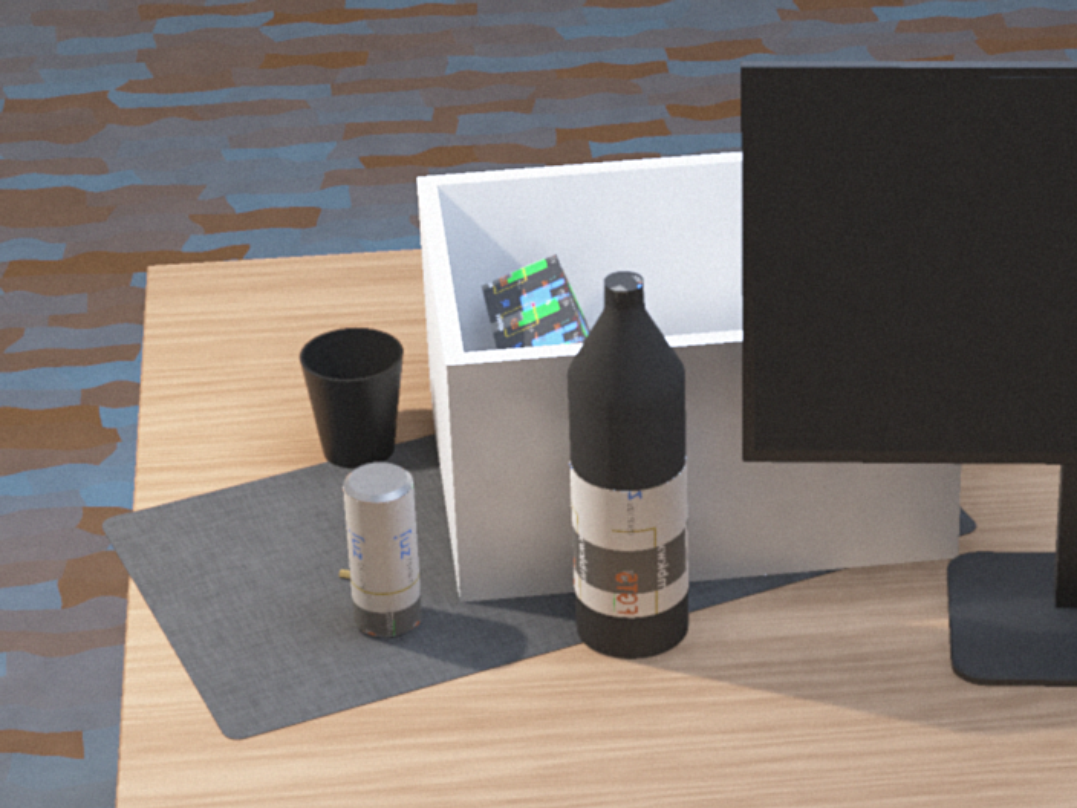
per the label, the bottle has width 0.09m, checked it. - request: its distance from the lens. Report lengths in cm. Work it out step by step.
True size ≈ 9.0 cm (your figure)
Edges: (571, 466), (685, 463)
Size in pixels = √((685 − 571)² + (466 − 463)²) = 114 px
Focal length ≈ 3450 px
Depth = focal length × true size / size in pixels = 3450 × 9.0 / 114 = 272.4 cm
